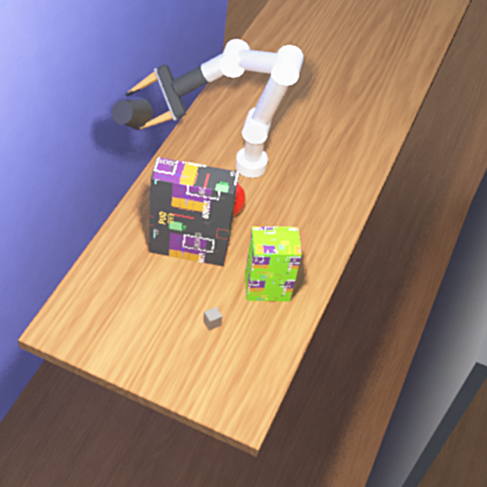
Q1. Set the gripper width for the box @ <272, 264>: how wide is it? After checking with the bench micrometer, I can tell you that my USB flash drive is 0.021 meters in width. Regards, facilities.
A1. Probably around 0.1 meters.

